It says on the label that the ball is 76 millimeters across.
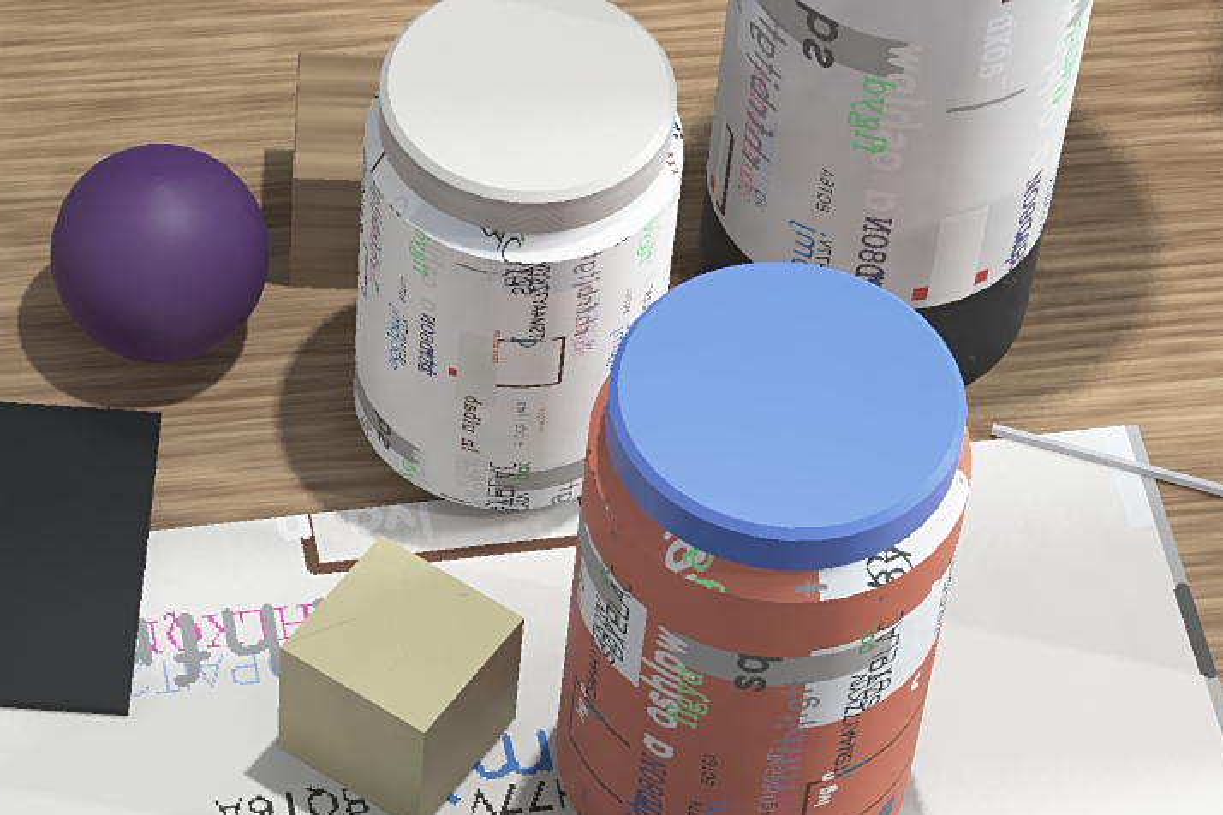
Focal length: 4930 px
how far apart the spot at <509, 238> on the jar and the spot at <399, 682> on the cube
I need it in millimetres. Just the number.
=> 150
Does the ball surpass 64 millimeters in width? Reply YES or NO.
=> YES
